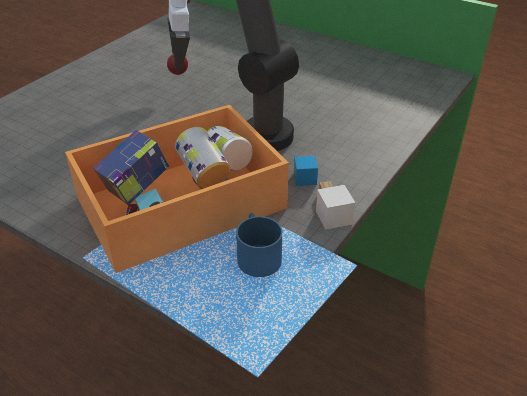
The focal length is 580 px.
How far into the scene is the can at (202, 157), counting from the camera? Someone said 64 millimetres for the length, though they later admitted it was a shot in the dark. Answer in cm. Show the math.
Actual span ≈ 12.5 cm
Edges: (185, 130), (218, 183)
Span in pixels = √((218 - 185)² + (183 - 130)²) = 62 px
Distance from the camera = focal length × actual span / span in pixels = 580 × 12.5 / 62 = 116.9 cm
